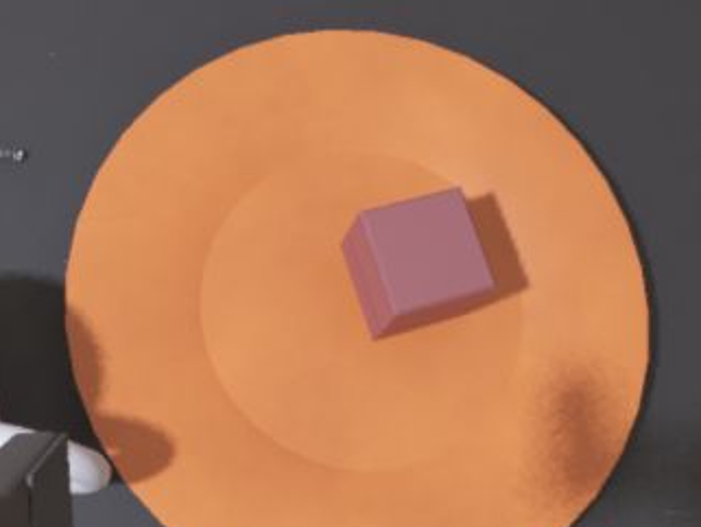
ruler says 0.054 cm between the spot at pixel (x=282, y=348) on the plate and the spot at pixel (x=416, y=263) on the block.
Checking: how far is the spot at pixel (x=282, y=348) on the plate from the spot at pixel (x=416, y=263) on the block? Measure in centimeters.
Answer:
That 0.054 cm doesn't fit this picture. I'd estimate 5.8 cm.
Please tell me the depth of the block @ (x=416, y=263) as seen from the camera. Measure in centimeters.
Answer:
About 39.5 cm.
